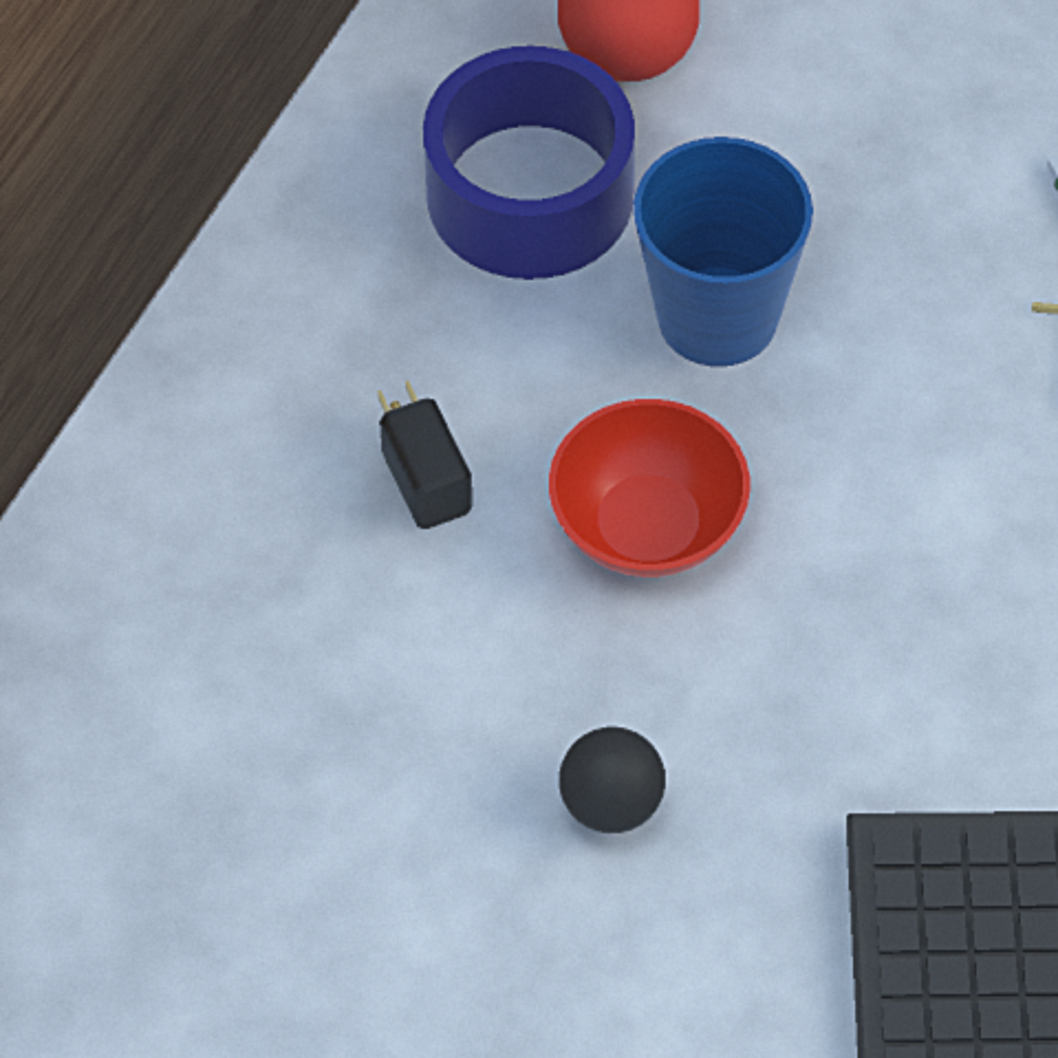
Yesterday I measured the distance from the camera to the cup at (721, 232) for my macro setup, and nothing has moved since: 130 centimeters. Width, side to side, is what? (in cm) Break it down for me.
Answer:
Depth ≈ 130.0 cm (given)
Edge pixels: (635, 222), (794, 275)
Apparent span = √((794 - 635)² + (275 - 222)²) = 168 px
Focal length ≈ 3860 px
Actual span = depth · apparent span / focal length = 130.0 · 168 / 3860 = 5.7 cm
